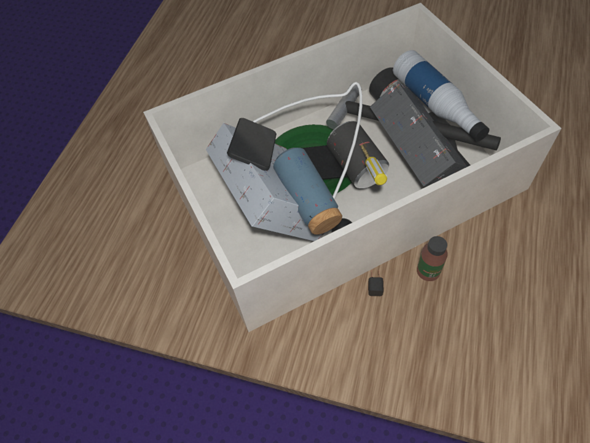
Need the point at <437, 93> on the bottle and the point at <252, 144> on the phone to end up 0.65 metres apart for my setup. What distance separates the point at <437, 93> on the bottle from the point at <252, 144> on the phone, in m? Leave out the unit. 0.354
